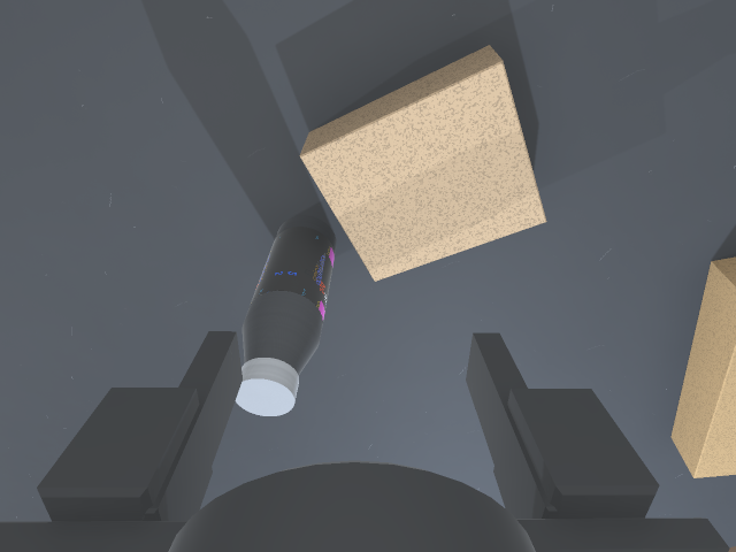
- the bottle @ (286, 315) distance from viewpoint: 9in.
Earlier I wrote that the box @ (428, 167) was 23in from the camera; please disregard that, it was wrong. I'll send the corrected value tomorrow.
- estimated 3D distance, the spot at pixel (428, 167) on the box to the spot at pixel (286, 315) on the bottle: 4in.
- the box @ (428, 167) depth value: 10in.
